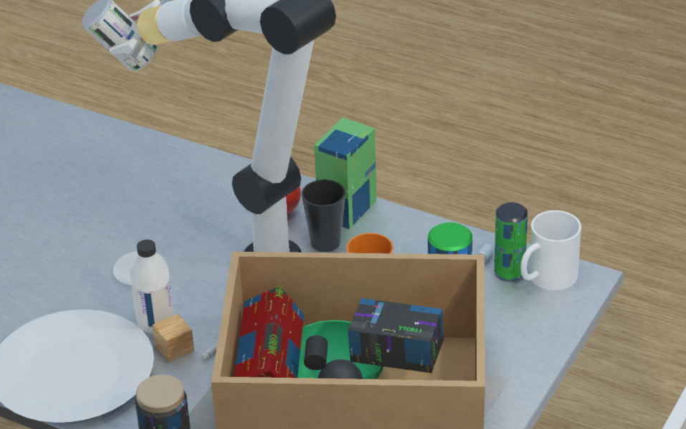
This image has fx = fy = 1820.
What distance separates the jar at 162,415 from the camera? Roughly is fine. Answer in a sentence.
The range from the camera to the jar at 162,415 is 273 centimetres.

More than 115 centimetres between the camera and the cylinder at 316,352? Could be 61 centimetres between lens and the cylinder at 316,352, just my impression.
yes

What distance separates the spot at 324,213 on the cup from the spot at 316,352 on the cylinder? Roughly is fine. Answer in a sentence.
A straight line from the spot at 324,213 on the cup to the spot at 316,352 on the cylinder would be 41 centimetres long.

